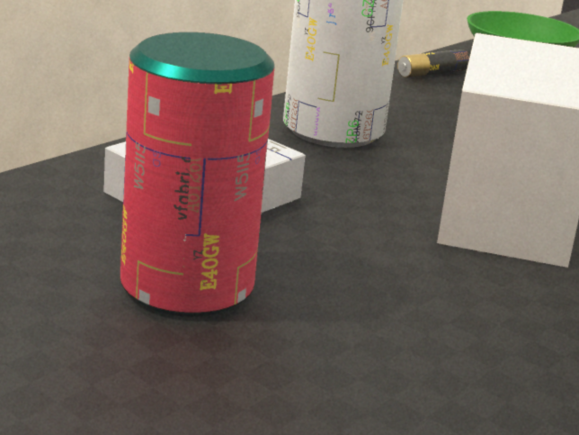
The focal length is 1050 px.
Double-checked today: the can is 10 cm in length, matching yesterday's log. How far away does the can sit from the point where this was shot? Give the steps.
True size = 10.0 cm (as stated)
Opposite edges: (178, 315), (204, 32)
Size in the image = sqrt((204 - 178)**2 + (315 - 32)**2) = 284 px
Distance = focal length * true size / size in the image = 1050 * 10.0 / 284 = 37.0 cm
